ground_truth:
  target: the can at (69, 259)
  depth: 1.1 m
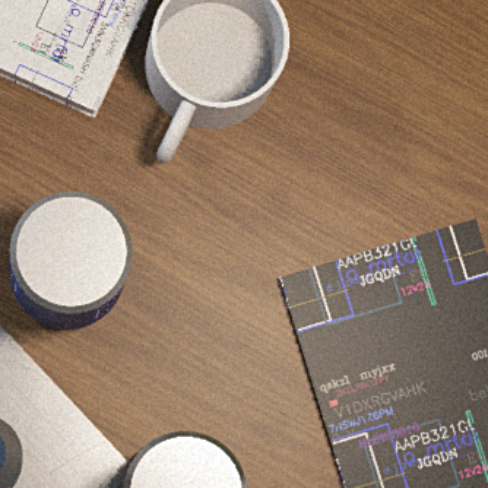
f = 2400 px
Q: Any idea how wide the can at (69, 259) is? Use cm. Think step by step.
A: Distance = 110.0 cm (as stated)
Edge pixels: (10, 260), (130, 260)
Span in the image = 130 − 10 = 120 px
Physical span = distance × span in the image ÷ focal length = 110.0 × 120 ÷ 2400 = 5.5 cm
